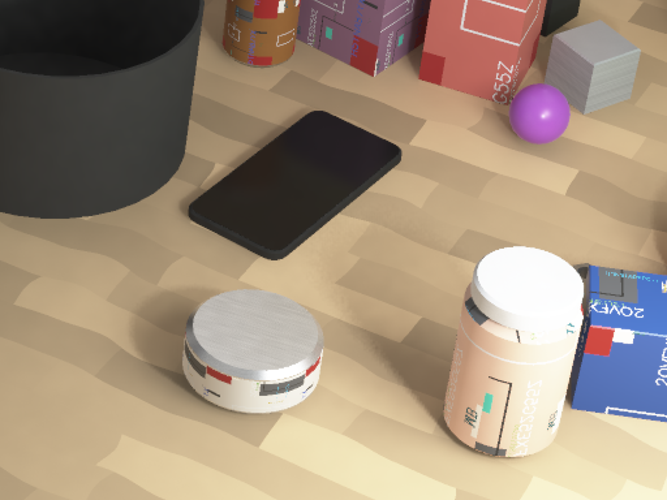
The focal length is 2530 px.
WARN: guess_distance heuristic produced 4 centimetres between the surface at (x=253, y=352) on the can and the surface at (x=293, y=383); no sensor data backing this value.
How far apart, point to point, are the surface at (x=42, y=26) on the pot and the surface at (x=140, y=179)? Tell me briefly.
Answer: About 18 centimetres.
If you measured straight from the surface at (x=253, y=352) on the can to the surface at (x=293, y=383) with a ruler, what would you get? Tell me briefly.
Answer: Looks like 3 centimetres.
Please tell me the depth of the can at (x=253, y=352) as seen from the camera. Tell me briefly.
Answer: Close to 153 centimetres.
